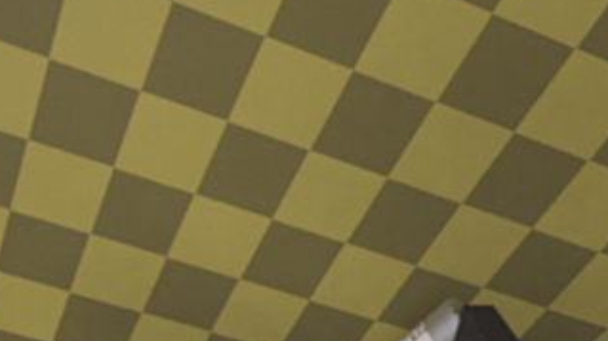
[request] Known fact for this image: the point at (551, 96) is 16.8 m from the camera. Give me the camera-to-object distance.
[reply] I think there's been a mix-up: it looks like 16.8 cm, not 16.8 m.
